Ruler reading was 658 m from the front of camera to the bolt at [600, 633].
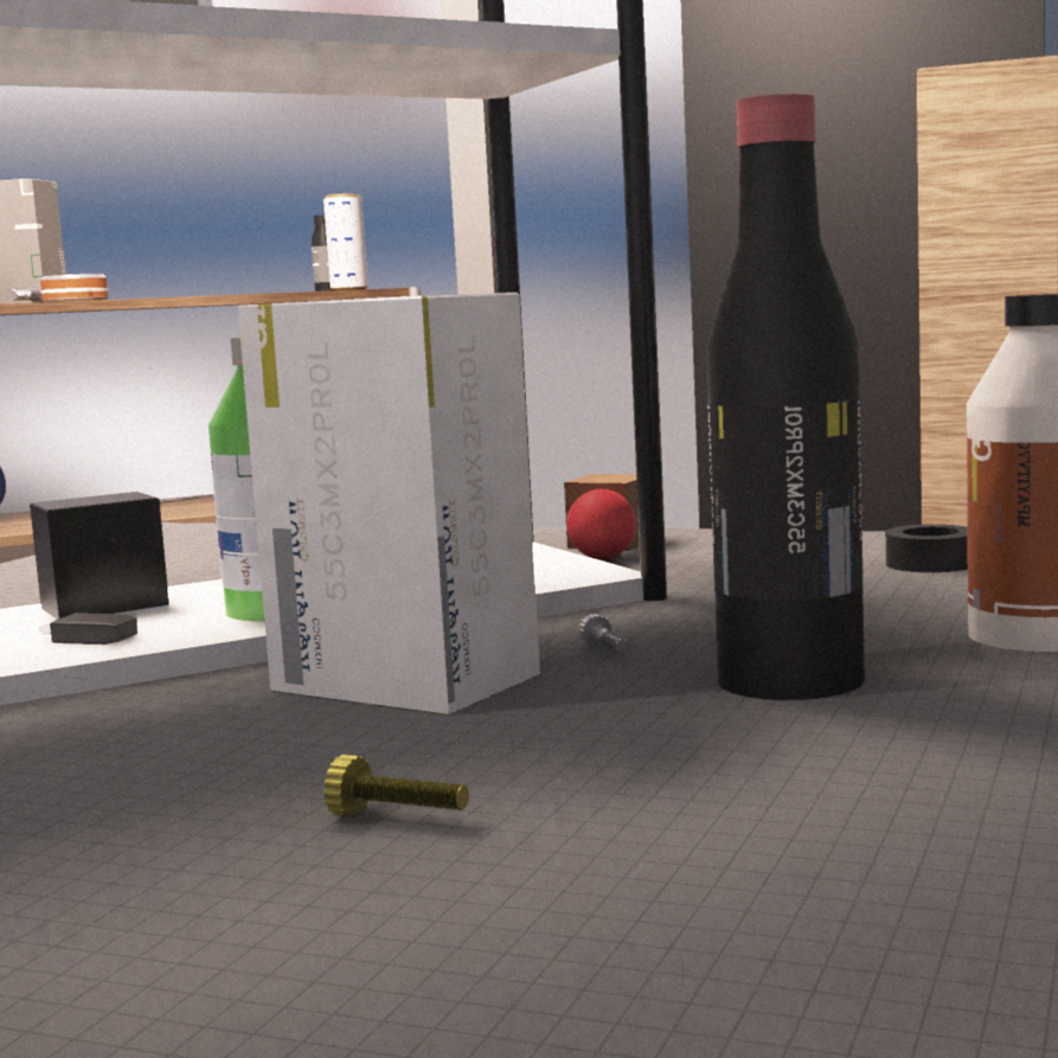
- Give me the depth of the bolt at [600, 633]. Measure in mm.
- It looks closer to 658 mm, so I'd double-check that 658 m.
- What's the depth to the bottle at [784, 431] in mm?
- 551 mm
